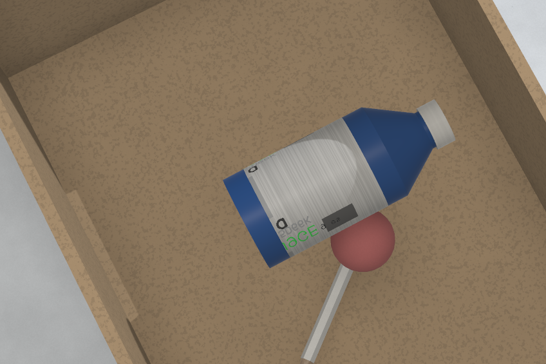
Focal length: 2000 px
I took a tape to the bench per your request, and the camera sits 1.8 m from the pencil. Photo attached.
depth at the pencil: 1.8 m
